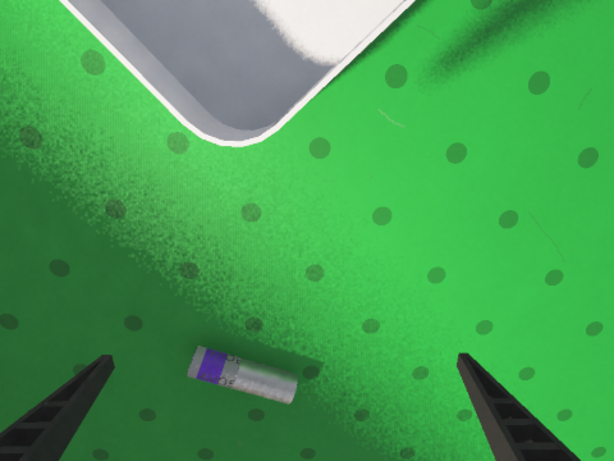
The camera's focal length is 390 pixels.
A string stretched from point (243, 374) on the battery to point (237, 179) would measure 11.6 cm.
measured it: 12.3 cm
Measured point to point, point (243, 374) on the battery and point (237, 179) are 12.3 cm apart.
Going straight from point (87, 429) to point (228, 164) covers 22.3 cm.
